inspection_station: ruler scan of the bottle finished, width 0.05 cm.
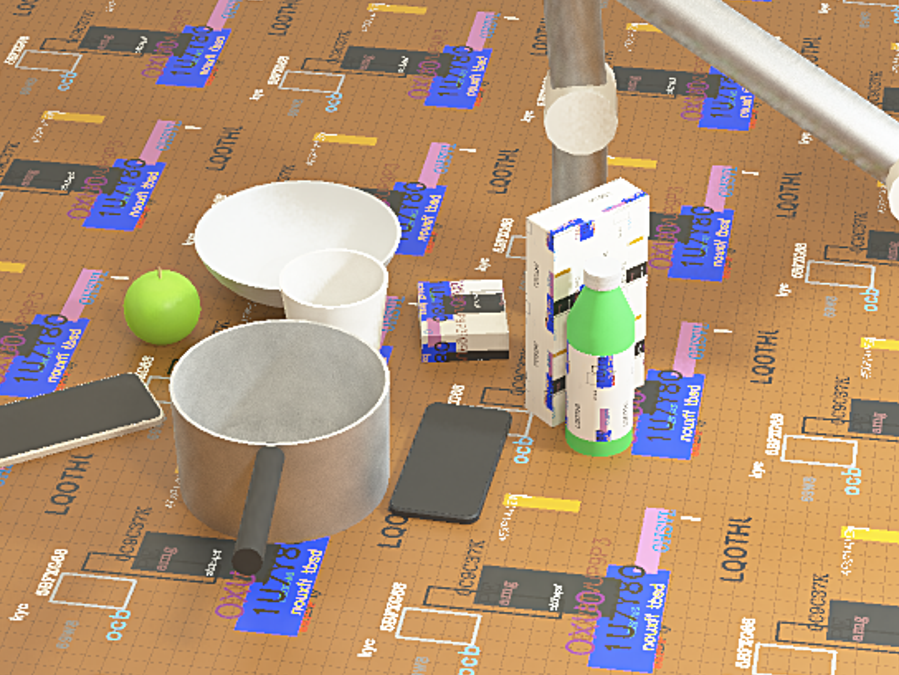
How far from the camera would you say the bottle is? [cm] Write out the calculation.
0.05 cm can't be right, so I'll go by the picture.
Actual size ≈ 5.2 cm
Opposite edges: (568, 355), (634, 357)
Size in pixels = √((634 − 568)² + (357 − 355)²) = 66 px
Focal length ≈ 3000 px
Distance = focal length × actual size / size in pixels = 3000 × 5.2 / 66 = 236.4 cm
